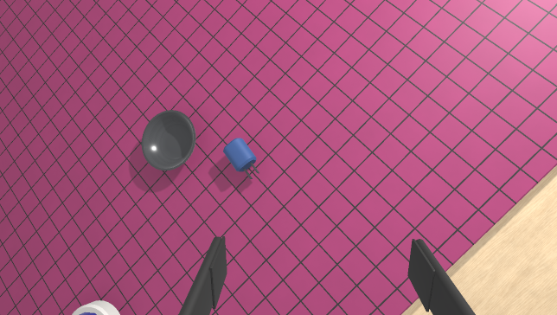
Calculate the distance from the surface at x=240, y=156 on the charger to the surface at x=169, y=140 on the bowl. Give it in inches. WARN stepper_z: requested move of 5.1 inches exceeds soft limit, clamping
5.4 inches

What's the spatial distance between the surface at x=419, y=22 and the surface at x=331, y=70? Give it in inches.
5.2 inches

